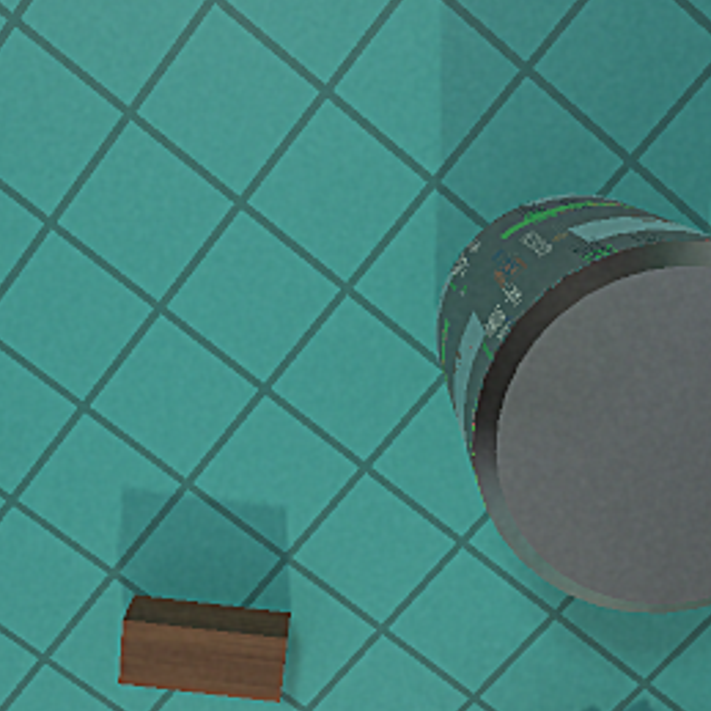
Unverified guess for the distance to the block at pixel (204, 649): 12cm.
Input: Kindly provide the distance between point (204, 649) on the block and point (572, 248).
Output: Measured in 3D, the distance from point (204, 649) on the block to point (572, 248) is 17cm.
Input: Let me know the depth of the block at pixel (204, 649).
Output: In camera coordinates, the block at pixel (204, 649) has a depth of 31cm.
